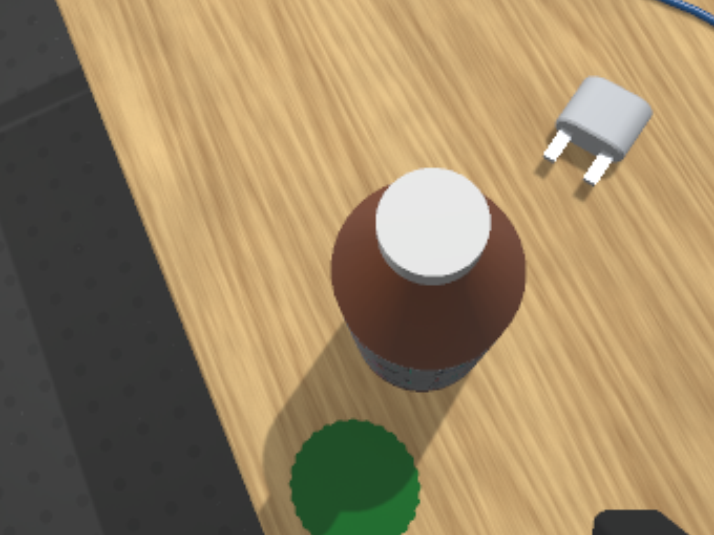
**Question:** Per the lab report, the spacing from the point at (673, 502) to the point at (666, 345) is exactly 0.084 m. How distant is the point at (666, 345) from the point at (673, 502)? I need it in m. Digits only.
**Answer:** 0.084

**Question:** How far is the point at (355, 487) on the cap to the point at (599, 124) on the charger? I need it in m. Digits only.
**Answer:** 0.246

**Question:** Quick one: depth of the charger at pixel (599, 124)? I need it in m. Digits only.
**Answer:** 0.501

